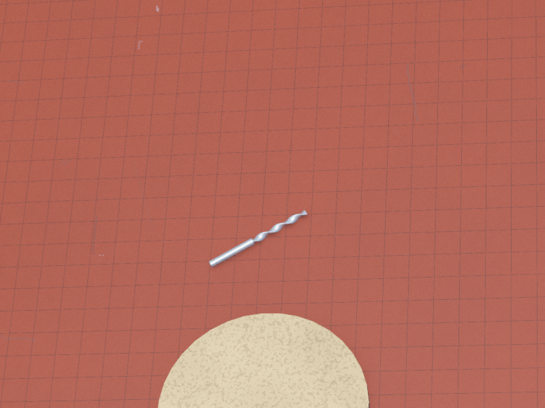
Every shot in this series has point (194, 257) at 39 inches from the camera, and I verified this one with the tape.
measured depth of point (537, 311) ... 37 inches
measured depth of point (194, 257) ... 39 inches
